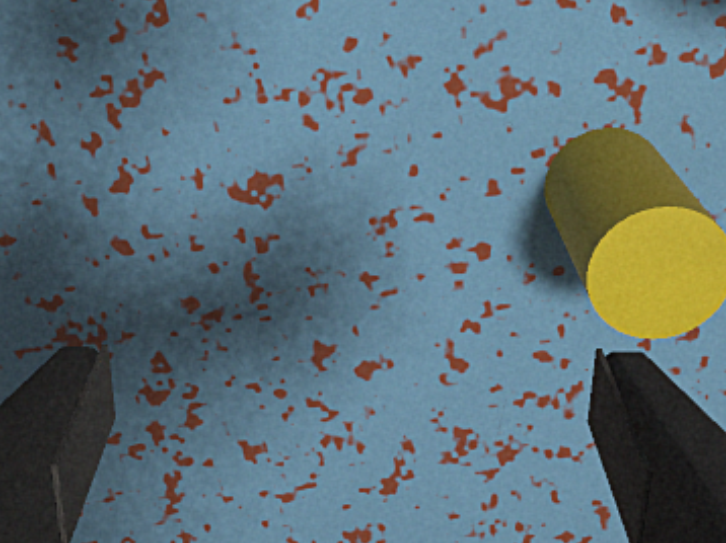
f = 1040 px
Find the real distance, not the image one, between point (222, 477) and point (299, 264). 9.3 centimetres
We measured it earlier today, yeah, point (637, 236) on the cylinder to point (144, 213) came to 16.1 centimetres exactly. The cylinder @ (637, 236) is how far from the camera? 27.6 centimetres
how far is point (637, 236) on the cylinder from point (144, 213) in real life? 16.1 centimetres
